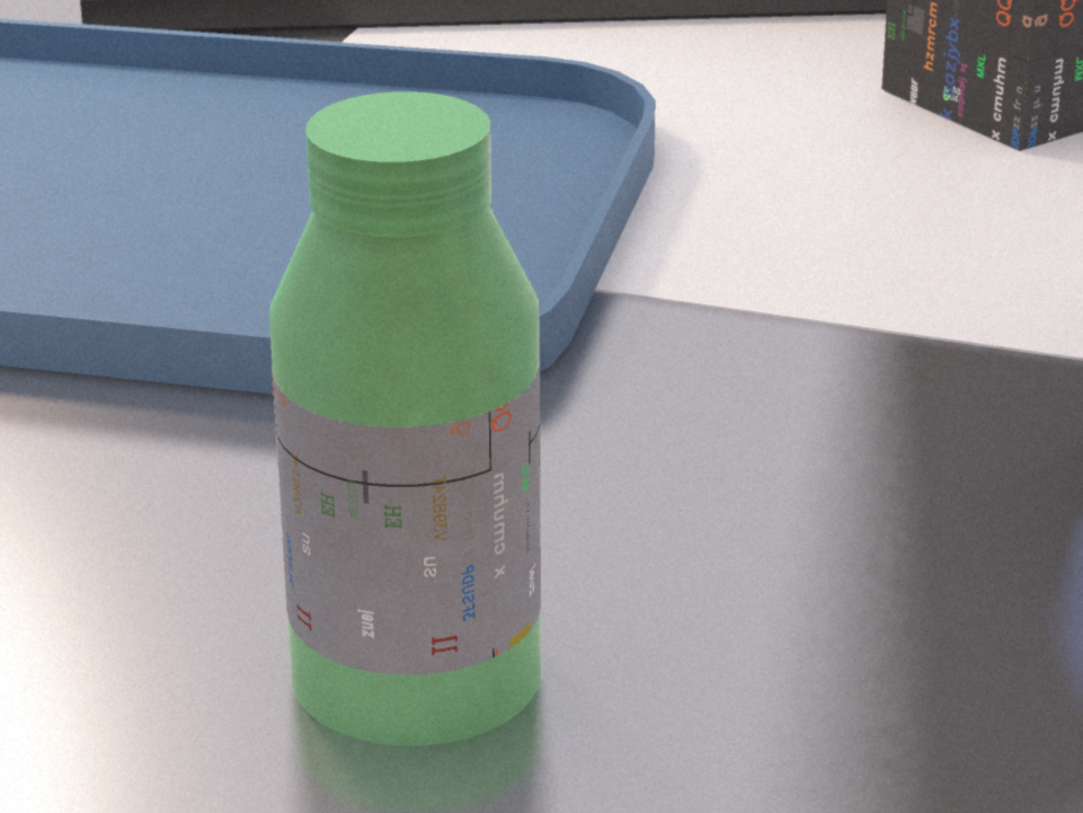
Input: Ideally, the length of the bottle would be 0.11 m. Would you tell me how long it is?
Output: 0.113 m
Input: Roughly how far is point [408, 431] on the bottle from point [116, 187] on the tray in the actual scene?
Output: 0.258 m
